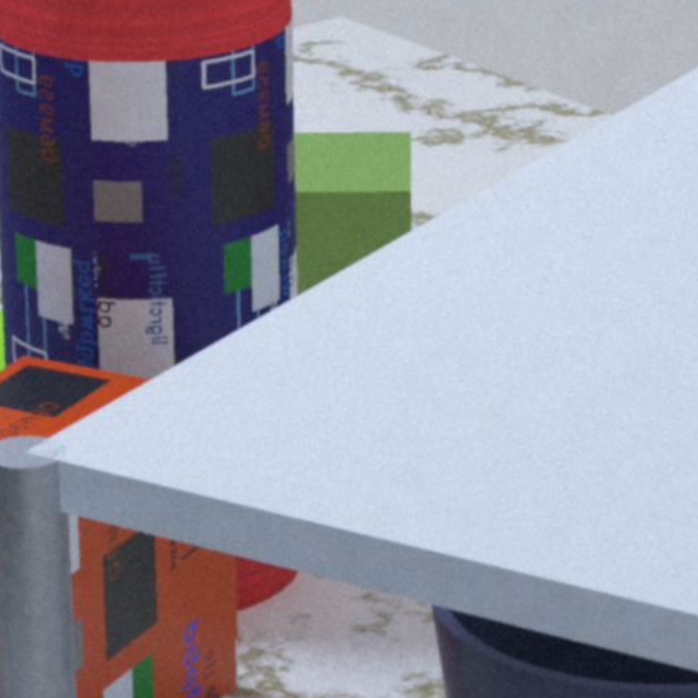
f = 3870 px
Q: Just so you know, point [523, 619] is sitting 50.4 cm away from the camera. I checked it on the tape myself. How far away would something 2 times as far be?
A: 100.8 cm
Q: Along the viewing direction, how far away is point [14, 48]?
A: 77 cm
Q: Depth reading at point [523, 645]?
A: 64.6 cm
